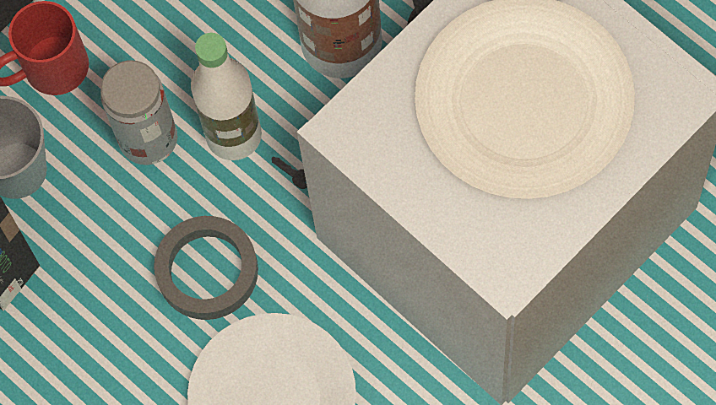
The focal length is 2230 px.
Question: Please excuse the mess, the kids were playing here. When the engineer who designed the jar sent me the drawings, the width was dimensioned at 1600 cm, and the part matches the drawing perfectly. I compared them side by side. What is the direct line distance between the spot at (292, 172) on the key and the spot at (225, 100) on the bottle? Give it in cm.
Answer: 16 cm

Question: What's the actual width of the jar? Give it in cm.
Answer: 1600 cm can't be right. It looks like about 6 cm.

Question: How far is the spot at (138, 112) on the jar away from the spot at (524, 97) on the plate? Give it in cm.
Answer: 42 cm

